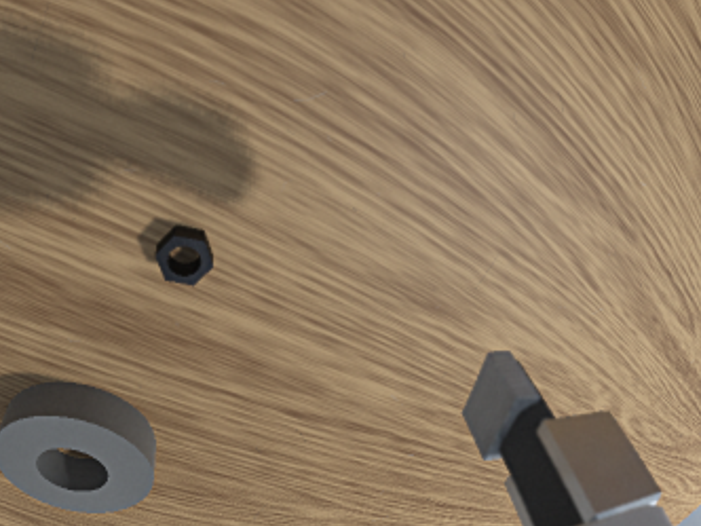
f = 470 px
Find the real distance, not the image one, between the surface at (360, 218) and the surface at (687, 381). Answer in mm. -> Somewhere around 312 mm.
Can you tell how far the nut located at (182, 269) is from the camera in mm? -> 142 mm from the camera.
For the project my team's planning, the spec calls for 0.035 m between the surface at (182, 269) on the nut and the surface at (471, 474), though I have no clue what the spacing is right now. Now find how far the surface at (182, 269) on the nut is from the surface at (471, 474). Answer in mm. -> ~215 mm
